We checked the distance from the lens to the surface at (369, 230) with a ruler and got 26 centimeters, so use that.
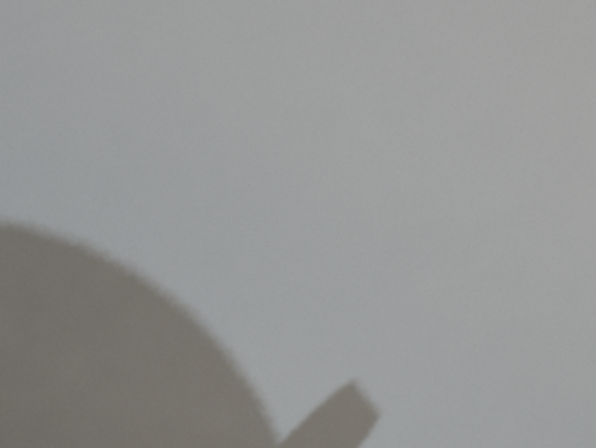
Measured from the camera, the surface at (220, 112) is 26 centimeters away.
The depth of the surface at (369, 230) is 26 centimeters.
